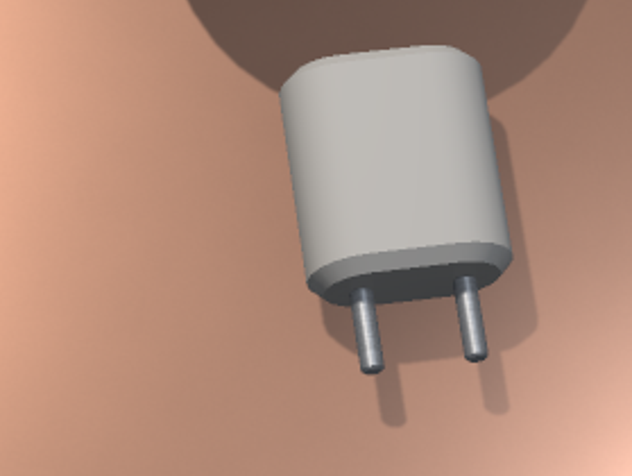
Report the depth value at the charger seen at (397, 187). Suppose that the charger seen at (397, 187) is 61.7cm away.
Measured from the camera, the charger seen at (397, 187) is 61.7cm away.
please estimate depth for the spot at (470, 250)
In camera coordinates, the spot at (470, 250) has a depth of 61.5cm.
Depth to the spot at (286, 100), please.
The distance from the camera to the spot at (286, 100) is 63cm.
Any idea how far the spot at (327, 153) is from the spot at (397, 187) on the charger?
Straight-line distance, the spot at (397, 187) on the charger to the spot at (327, 153): 1.4cm.
